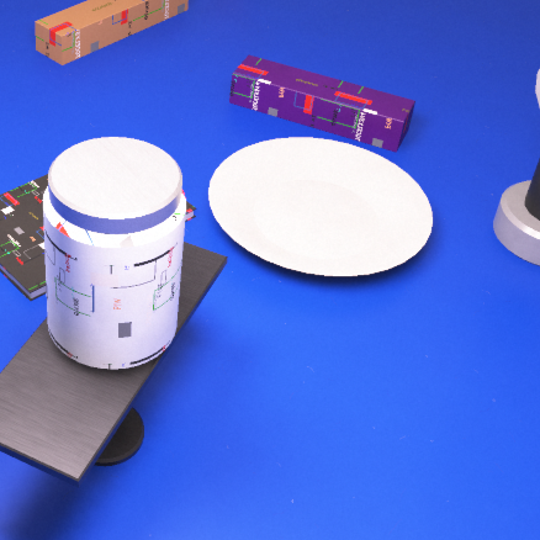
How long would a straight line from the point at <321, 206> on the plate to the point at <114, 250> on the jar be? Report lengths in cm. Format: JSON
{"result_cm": 41.6}
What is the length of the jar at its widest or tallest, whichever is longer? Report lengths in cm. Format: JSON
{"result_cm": 14.3}
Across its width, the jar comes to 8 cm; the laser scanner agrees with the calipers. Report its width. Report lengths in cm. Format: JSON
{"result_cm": 8}
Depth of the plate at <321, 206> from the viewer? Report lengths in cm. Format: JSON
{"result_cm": 89.4}
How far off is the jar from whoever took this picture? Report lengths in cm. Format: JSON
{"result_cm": 52.5}
